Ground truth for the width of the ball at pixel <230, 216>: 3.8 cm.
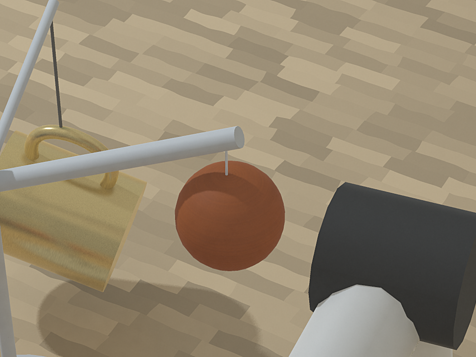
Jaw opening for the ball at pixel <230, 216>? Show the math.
Actual size ≈ 3.8 cm (given)
So the width is 3.8 cm.
